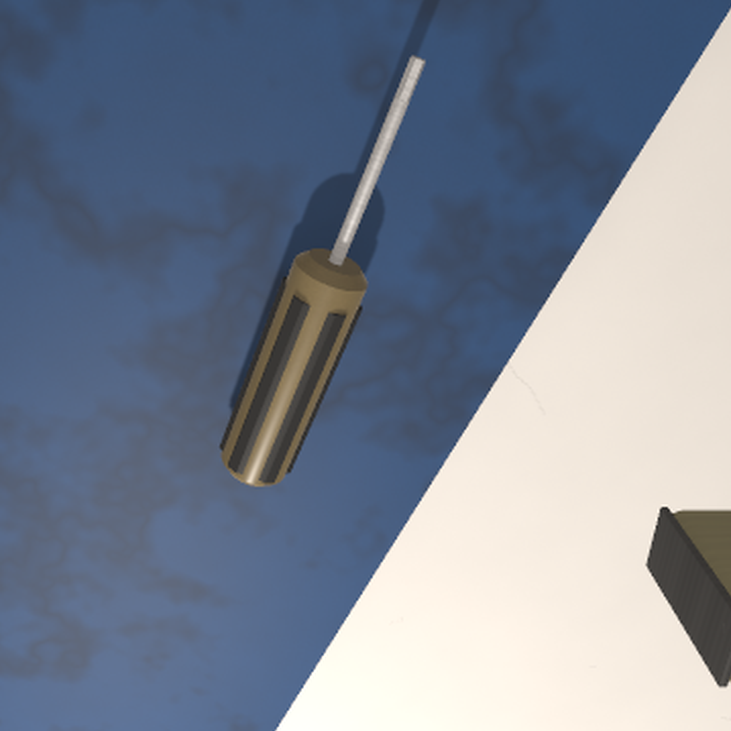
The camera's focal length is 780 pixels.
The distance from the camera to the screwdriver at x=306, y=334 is 8.1 in.
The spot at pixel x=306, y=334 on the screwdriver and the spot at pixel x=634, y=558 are 6.3 in apart.
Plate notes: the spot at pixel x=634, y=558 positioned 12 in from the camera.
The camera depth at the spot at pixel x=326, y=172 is 8.5 in.
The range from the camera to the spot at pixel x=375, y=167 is 8 in.
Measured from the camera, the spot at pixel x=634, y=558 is 12 in away.
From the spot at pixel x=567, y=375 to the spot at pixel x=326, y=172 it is 4.1 in.
